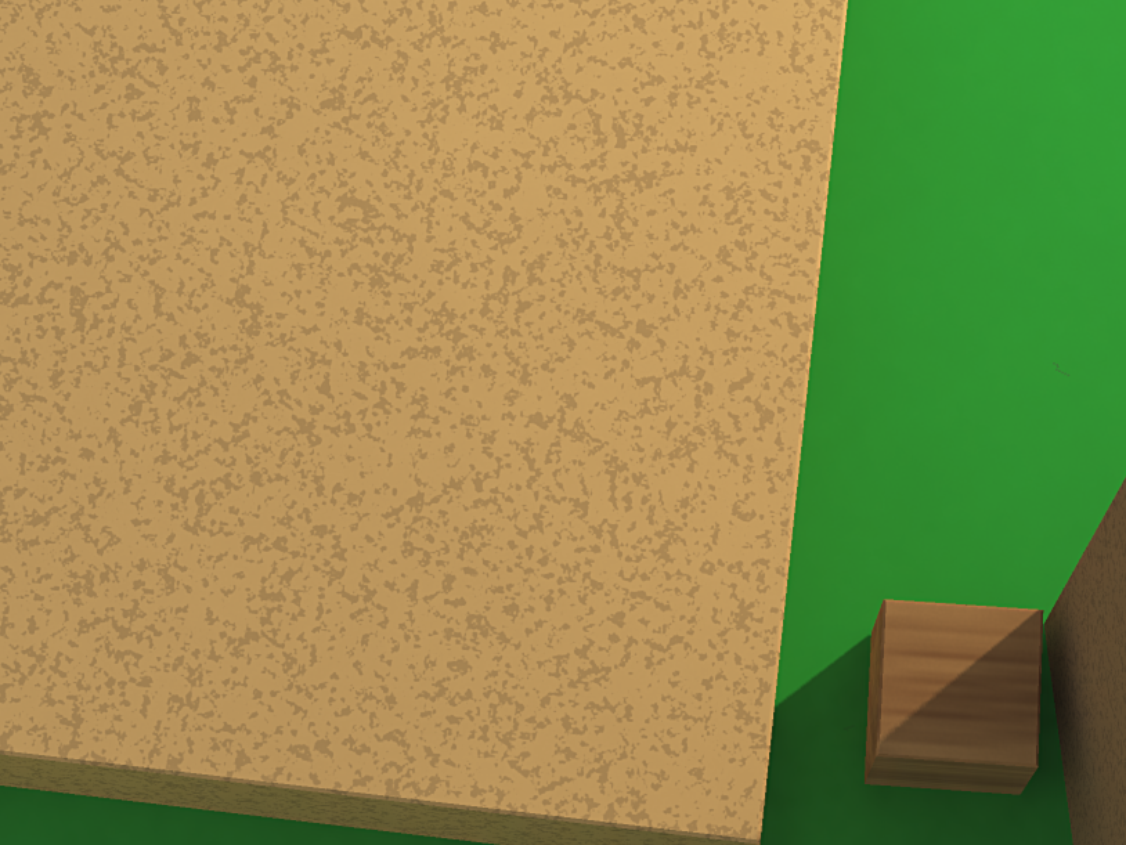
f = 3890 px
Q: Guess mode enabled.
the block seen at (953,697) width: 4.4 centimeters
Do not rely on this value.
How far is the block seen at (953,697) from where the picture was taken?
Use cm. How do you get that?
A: Physical size: about 3.8 cm
Endpoints: (869, 691), (1040, 702)
Size in the image = sqrt((1040 - 869)^2 + (702 - 691)^2) = 171 px
Depth = focal length * physical size / size in the image = 3890 * 3.8 / 171 = 86.4 cm
